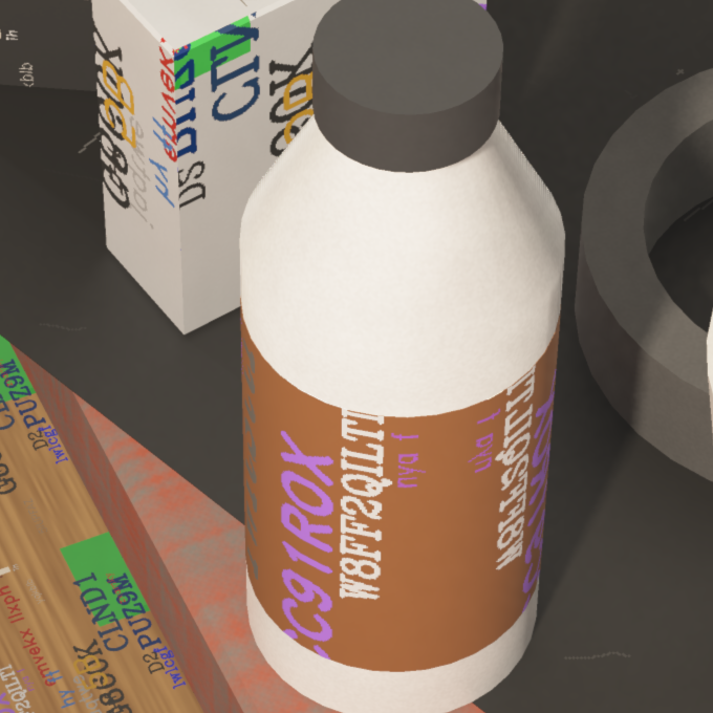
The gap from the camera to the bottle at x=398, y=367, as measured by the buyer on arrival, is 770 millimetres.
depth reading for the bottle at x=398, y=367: 770 millimetres.
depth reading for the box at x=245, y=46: 881 millimetres.
